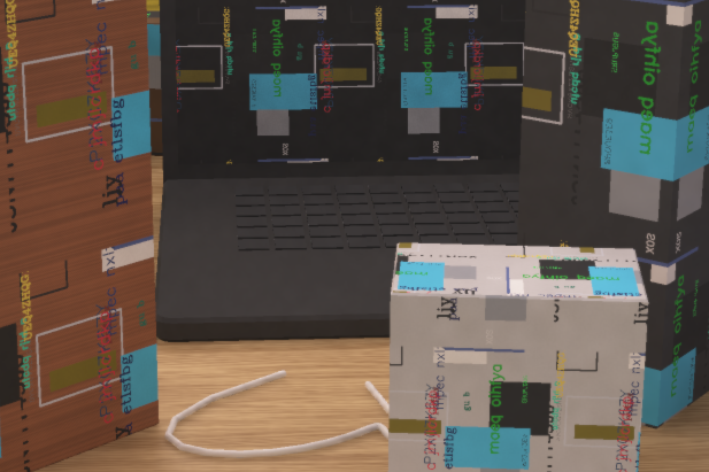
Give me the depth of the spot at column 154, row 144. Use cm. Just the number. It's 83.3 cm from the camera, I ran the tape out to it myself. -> 83.3
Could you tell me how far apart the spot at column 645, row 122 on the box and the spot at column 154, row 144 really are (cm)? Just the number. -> 35.5
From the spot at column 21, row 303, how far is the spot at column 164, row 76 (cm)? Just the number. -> 27.7
